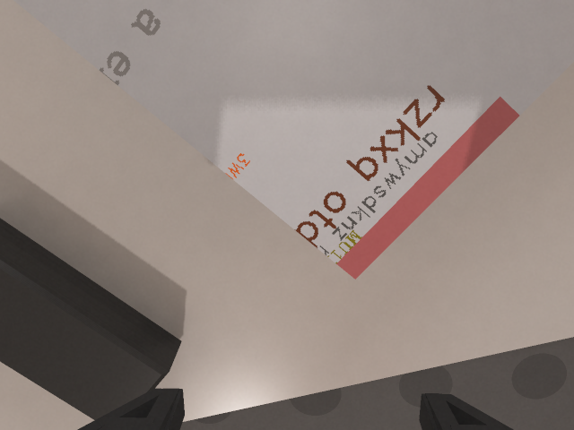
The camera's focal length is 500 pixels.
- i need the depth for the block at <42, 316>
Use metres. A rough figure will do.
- Approx. 0.11 m
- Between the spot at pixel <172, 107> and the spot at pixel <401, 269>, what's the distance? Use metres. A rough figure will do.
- Approx. 0.07 m
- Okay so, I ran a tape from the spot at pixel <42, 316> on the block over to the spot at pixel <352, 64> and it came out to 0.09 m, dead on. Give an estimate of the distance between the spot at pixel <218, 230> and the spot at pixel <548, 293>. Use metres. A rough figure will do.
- Approx. 0.09 m
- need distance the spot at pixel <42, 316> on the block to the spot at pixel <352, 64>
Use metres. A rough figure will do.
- 0.09 m
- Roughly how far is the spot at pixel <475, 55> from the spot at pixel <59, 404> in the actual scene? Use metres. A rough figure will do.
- Approx. 0.14 m
